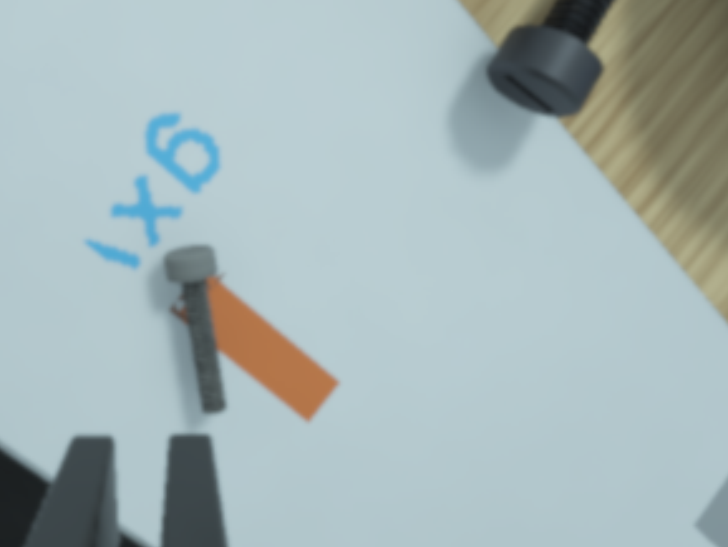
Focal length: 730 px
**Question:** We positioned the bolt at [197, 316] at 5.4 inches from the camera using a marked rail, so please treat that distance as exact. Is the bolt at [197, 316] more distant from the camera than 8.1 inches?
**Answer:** no

